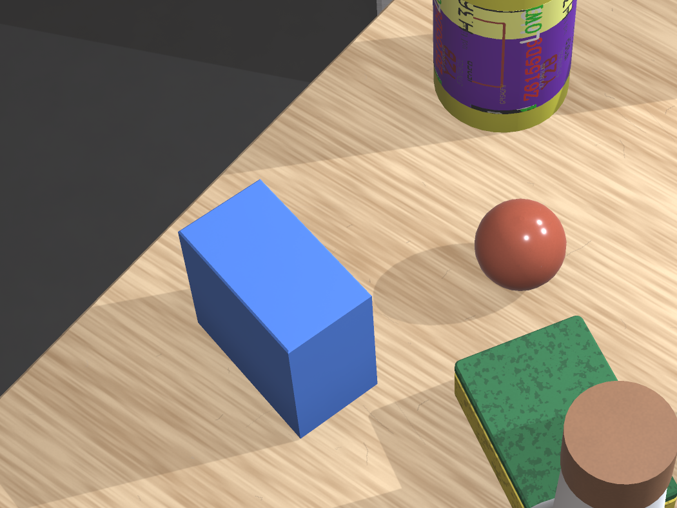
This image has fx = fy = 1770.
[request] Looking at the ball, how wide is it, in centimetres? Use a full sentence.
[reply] Edge to edge, the ball spans 4.2 cm.
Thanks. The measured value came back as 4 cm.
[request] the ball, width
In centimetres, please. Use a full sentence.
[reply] The true width of the ball is 4 cm.
